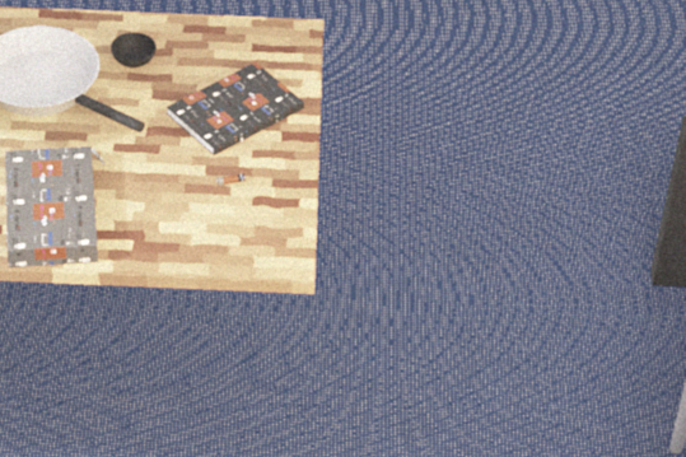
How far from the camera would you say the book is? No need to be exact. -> 399 centimeters
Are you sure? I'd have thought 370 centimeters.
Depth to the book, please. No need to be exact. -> 399 centimeters
